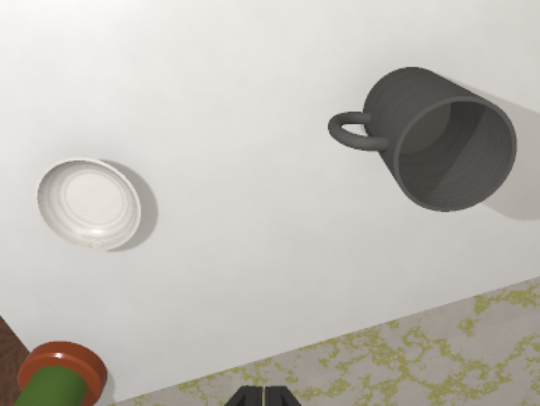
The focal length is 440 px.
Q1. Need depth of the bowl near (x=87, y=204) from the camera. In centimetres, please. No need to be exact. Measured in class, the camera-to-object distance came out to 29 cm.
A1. 29 cm

